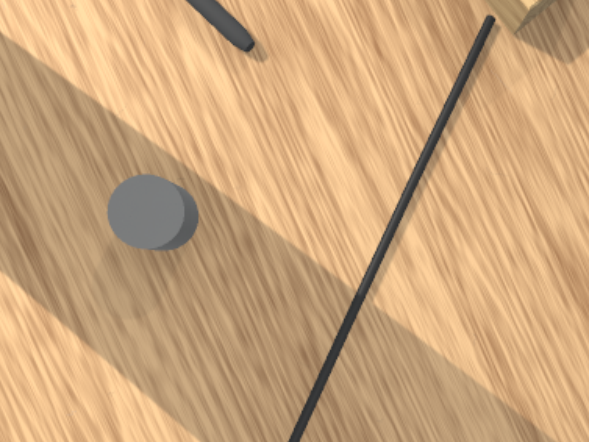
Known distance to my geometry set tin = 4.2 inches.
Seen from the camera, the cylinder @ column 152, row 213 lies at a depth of 10.8 inches.
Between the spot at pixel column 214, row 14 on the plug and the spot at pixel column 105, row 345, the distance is 6.6 inches.
